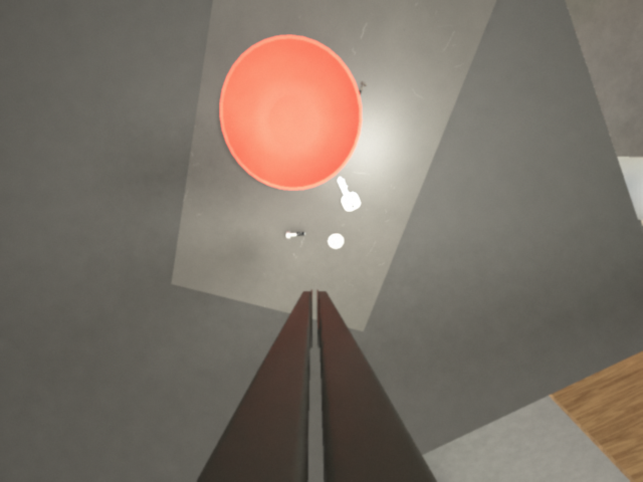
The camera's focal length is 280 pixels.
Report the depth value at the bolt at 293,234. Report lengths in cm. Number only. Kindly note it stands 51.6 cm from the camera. 51.6
